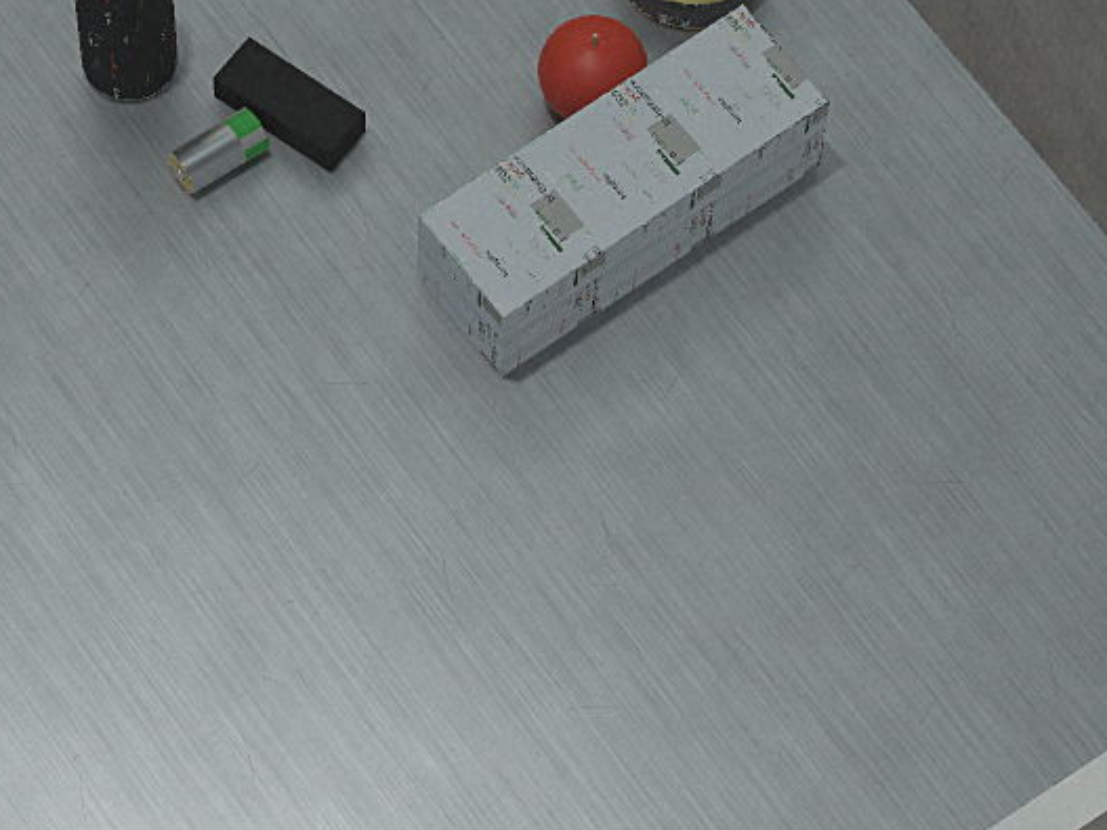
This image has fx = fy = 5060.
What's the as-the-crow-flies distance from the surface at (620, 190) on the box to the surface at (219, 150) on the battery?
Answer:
0.23 m
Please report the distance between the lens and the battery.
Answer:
2.75 m
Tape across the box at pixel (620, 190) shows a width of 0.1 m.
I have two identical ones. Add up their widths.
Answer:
0.2 m
